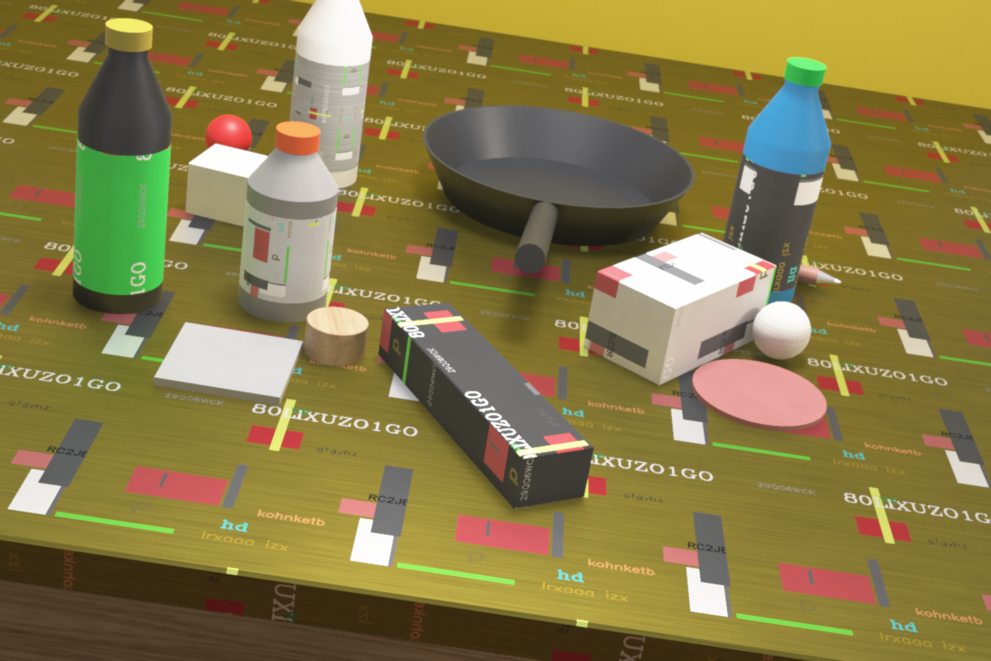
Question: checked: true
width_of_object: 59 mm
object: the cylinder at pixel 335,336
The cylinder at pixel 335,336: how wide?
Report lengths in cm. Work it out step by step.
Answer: Actual span ≈ 5.9 cm (as stated)
There's nothing to calculate: the width is 5.9 cm.
